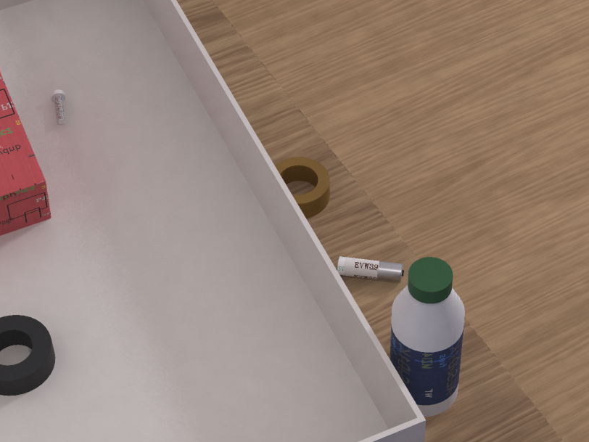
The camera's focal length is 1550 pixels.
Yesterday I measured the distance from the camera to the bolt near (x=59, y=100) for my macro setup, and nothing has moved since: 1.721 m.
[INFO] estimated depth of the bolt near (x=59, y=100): 1.721 m.
